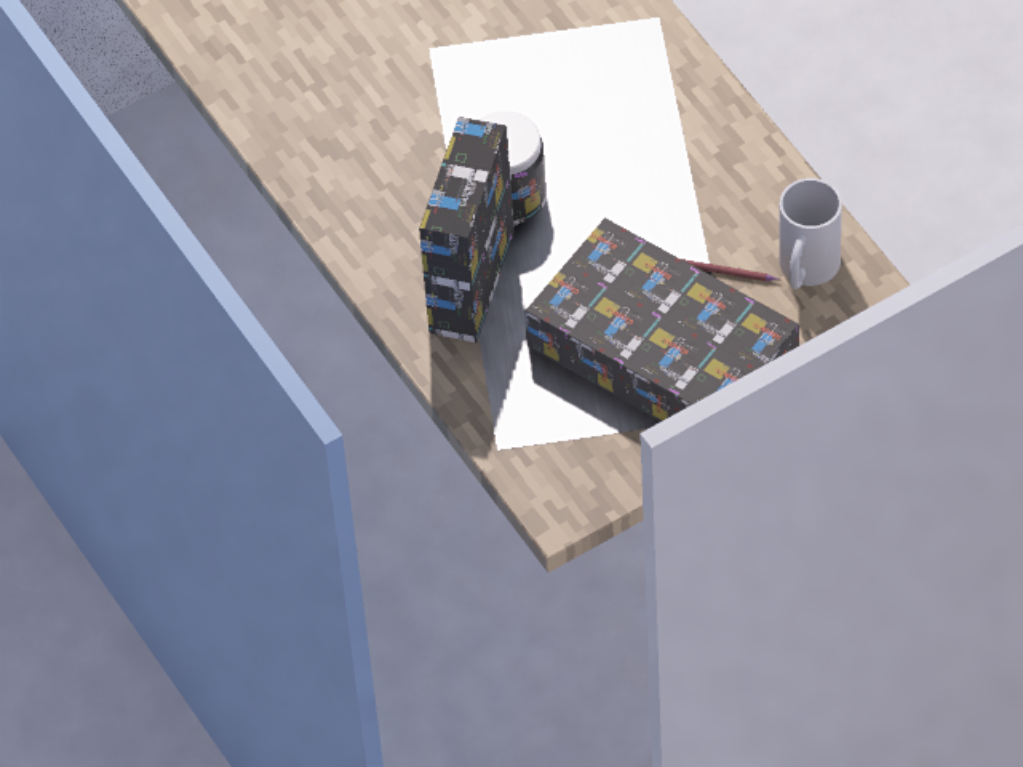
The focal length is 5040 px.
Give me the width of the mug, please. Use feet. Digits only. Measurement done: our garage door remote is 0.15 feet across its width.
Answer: 0.2
